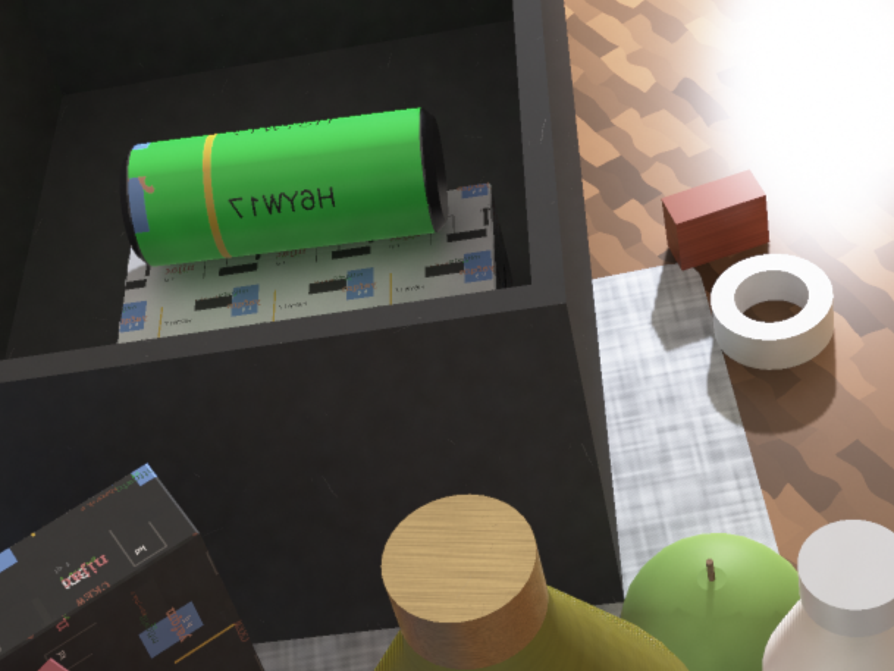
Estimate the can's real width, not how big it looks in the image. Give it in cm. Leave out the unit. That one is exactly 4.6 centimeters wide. 4.6
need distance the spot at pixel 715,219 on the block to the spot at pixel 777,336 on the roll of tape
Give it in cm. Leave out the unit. 6.5
